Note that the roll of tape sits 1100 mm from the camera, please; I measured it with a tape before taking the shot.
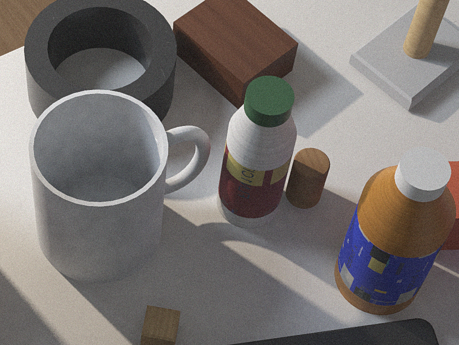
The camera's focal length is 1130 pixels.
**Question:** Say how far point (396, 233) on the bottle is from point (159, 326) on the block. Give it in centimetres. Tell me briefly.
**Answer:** Straight line: 20.9 cm.

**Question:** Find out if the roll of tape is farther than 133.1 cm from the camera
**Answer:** Nope.

